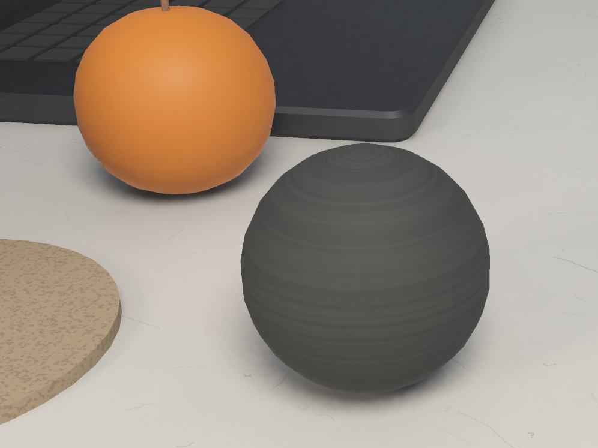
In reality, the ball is 0.054 meters wide.
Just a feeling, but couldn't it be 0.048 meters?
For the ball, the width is 0.054 meters.
